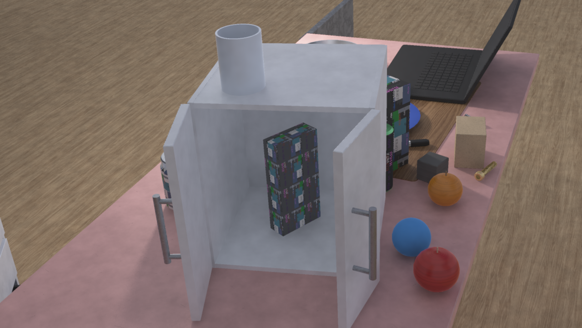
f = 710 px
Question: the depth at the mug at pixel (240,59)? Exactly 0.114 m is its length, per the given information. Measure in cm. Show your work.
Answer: Actual span ≈ 11.4 cm (as stated)
Edge pixels: (237, 24), (244, 95)
Span in pixels = √((244 − 237)² + (95 − 24)²) = 71 px
Distance from the camera = focal length × actual span ÷ span in pixels = 710 × 11.4 ÷ 71 = 114.0 cm
